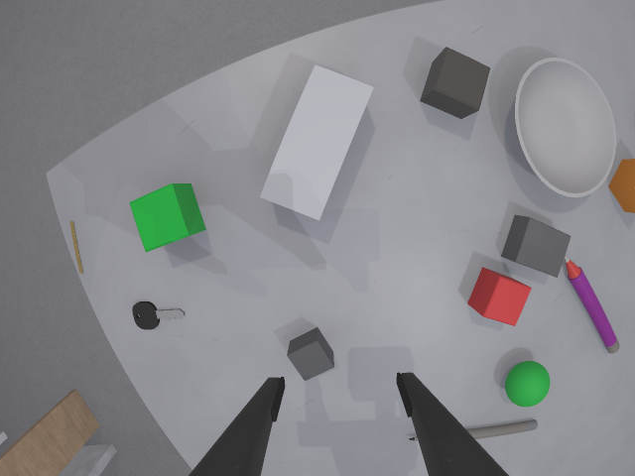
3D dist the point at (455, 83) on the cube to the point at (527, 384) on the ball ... 23 centimeters
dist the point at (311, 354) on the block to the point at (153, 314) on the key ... 13 centimeters
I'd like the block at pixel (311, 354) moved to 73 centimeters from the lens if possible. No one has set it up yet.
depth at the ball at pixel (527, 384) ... 21 centimeters
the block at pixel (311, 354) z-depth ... 22 centimeters
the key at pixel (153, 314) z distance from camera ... 24 centimeters
